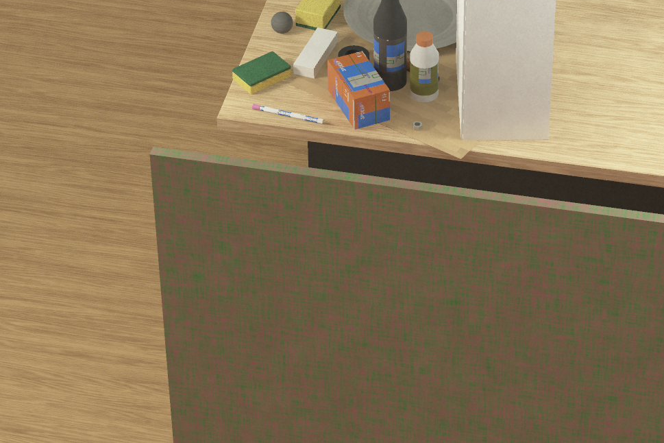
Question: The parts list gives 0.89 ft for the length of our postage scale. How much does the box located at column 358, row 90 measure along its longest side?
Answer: 0.5 ft

